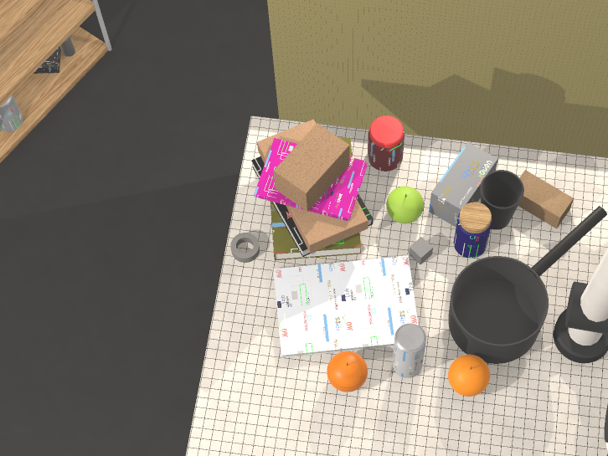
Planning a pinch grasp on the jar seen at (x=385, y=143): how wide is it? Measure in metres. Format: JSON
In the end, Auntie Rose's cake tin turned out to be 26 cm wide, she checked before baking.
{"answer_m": 0.06}
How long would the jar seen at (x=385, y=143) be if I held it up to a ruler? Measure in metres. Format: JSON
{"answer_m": 0.11}
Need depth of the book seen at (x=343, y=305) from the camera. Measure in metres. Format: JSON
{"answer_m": 2.27}
